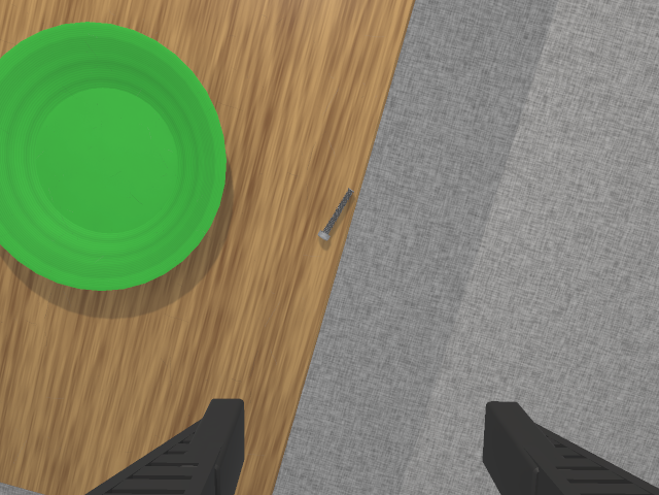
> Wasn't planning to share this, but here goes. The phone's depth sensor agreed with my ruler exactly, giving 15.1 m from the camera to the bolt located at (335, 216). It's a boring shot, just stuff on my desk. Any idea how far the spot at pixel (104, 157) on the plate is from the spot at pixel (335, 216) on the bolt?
Around 7.3 inches, point to point.
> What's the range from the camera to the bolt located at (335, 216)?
That 15.1 m doesn't fit this picture. I'd estimate 15.1 inches.
